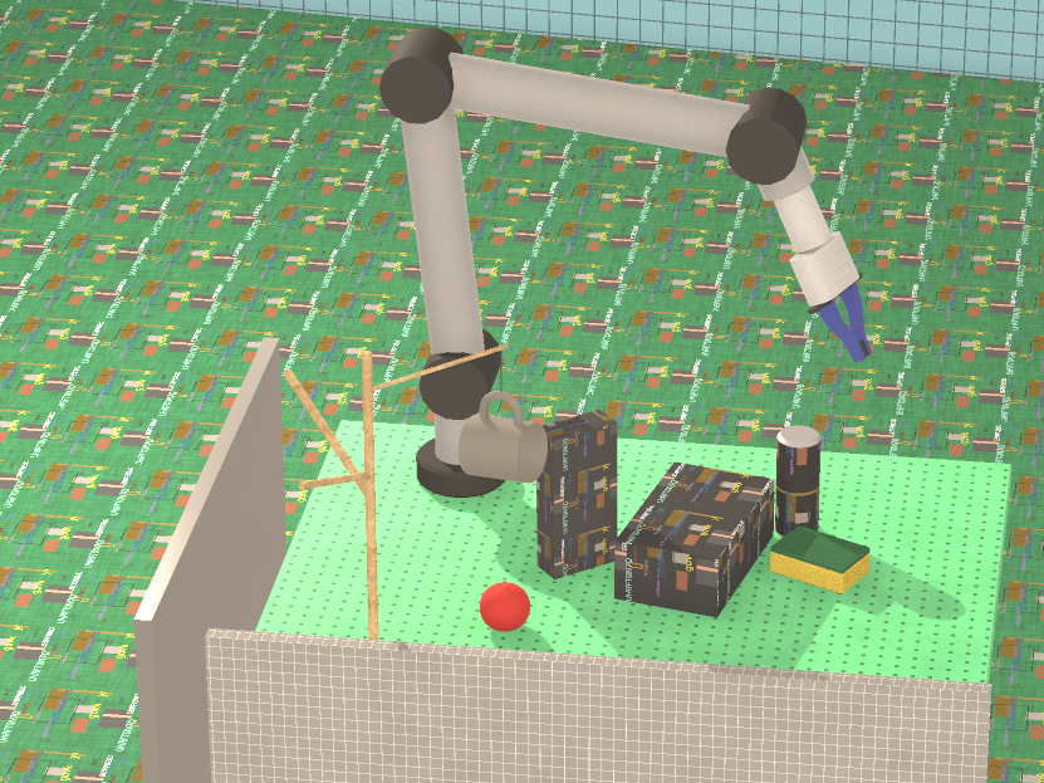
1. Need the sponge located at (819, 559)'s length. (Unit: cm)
about 12 centimeters
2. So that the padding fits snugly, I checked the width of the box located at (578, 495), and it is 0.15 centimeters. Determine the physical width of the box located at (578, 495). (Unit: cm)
That 0.15 centimeters doesn't fit this picture. I'd estimate 10 centimeters.
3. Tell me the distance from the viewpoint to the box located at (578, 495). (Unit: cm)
about 518 centimeters
